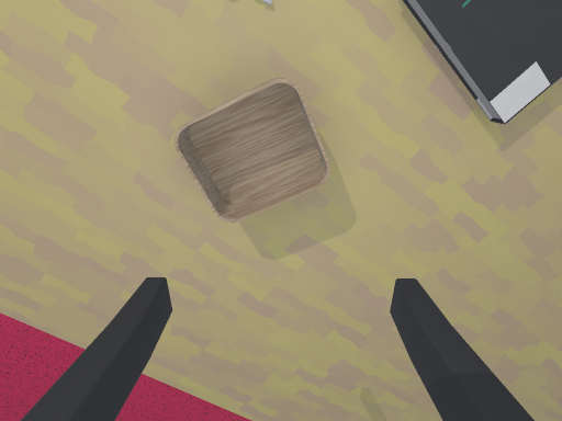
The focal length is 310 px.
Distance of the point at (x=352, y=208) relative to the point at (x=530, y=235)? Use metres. 0.178 m
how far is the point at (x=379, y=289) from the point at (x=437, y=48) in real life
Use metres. 0.221 m
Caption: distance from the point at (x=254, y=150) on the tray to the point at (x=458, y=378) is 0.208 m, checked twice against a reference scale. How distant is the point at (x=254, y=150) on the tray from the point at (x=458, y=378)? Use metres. 0.208 m
